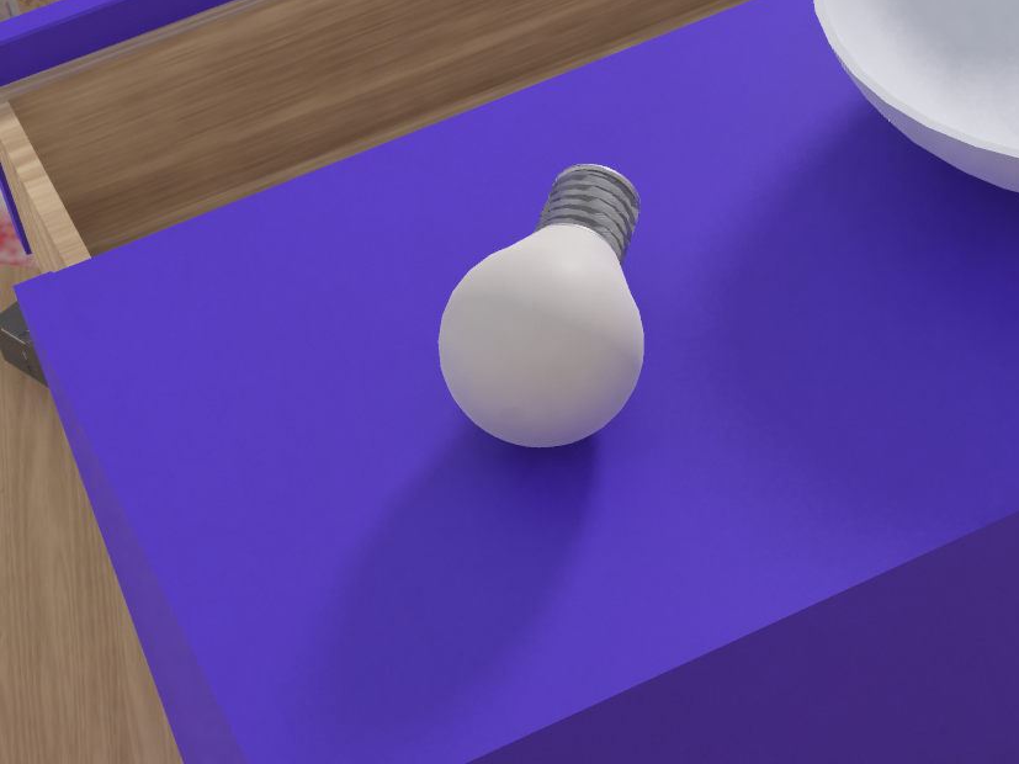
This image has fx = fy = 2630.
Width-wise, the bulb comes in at 1.9 inches.
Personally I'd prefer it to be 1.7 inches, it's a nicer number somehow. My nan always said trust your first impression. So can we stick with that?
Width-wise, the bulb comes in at 1.9 inches.
